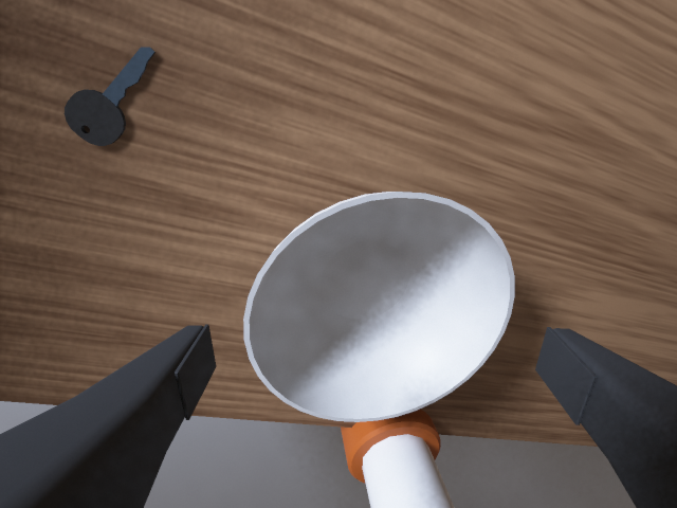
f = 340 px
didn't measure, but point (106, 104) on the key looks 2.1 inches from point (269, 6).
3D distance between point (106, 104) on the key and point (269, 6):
3.8 inches.
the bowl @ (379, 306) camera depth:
10.1 inches.
